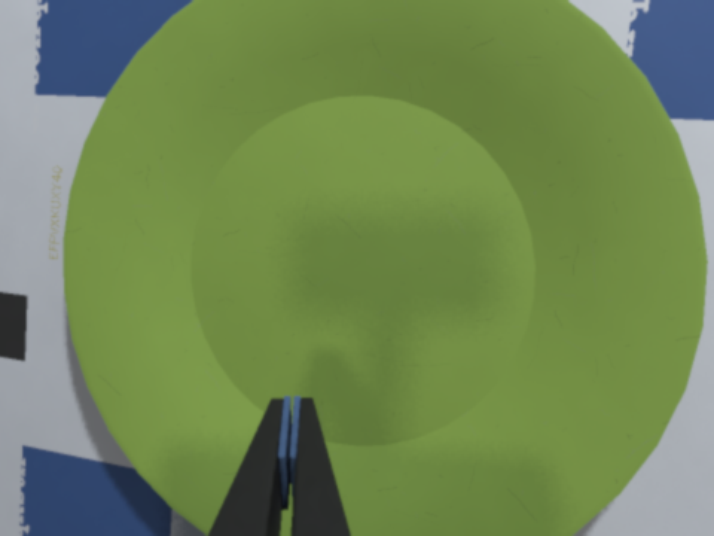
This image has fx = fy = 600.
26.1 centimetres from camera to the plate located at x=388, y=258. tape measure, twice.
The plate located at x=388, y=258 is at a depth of 26.1 centimetres.
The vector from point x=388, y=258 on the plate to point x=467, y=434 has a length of 8.2 centimetres.
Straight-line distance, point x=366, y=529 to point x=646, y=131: 19.5 centimetres.
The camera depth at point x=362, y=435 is 26.9 centimetres.
